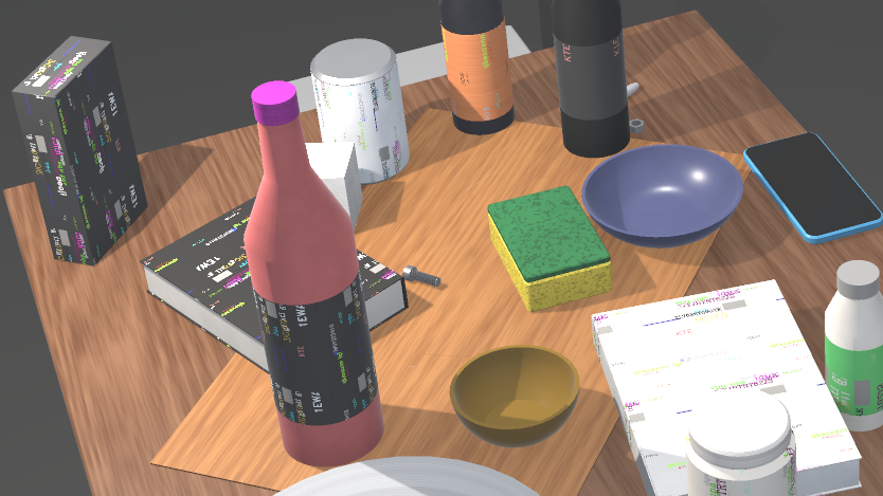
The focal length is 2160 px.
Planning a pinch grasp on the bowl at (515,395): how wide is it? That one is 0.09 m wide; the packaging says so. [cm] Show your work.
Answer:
True size = 9.0 cm (from the question)
No estimate is needed, so the answer is 9.0 cm.
